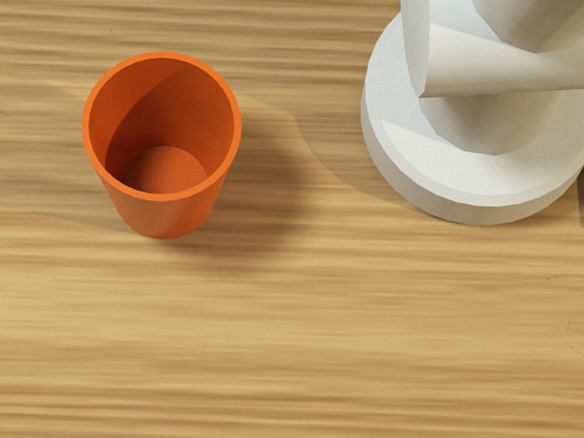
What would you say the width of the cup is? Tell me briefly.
About 66mm across.

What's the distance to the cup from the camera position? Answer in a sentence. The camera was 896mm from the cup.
The camera is 896mm from the cup.

